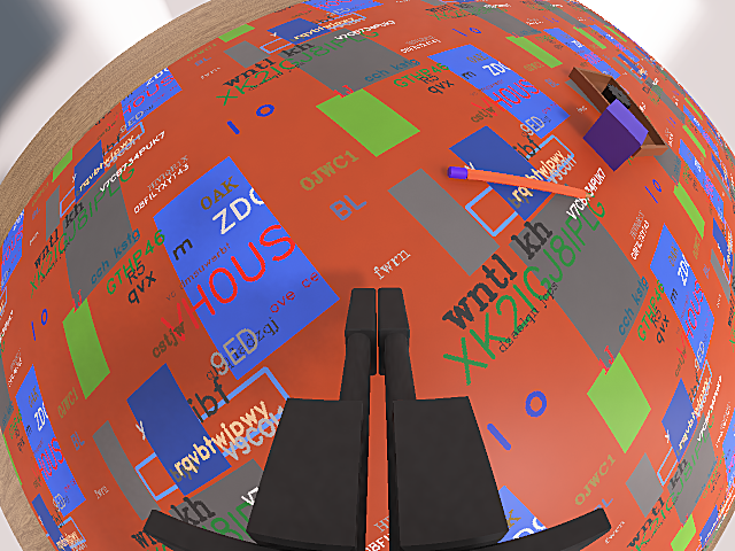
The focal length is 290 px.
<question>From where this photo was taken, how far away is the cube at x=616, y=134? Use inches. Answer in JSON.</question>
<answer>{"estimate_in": 6.7}</answer>
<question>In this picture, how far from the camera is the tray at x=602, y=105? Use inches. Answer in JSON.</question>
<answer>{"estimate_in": 8.5}</answer>
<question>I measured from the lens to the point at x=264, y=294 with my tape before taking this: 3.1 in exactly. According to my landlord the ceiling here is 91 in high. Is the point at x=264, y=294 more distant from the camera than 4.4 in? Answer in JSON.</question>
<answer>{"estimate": false}</answer>
